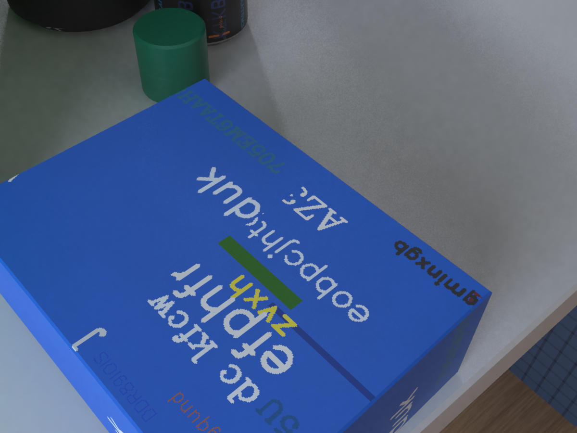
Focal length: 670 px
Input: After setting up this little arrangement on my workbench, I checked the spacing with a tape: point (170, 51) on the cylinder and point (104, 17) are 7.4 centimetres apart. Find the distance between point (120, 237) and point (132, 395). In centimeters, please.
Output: 5.1 centimetres
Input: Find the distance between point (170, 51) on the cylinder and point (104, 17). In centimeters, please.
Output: 7.4 centimetres
